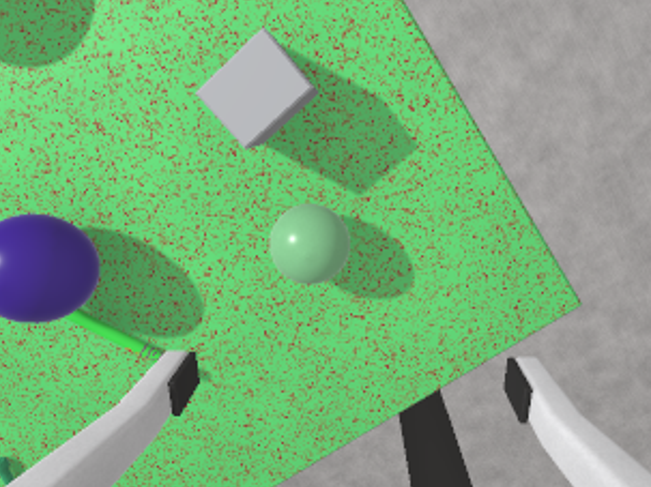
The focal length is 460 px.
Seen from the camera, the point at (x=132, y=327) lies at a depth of 28.8 cm.
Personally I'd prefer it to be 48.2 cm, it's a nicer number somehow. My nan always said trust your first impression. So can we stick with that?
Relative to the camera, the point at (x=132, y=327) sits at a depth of 28.8 cm.
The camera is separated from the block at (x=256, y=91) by 20.5 cm.
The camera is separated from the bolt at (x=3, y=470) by 31.3 cm.
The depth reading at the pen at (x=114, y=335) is 28.2 cm.
